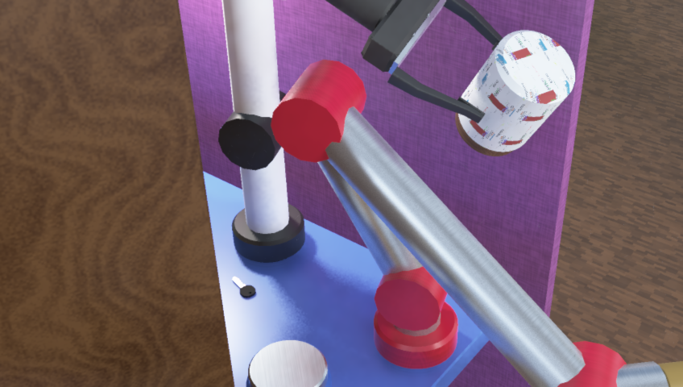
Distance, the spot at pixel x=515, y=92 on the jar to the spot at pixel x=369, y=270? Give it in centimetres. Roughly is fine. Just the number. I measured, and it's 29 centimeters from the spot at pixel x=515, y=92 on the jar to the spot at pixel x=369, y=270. 29
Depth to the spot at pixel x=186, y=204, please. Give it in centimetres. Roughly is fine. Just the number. 58
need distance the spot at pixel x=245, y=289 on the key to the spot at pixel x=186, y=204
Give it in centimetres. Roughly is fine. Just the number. 37
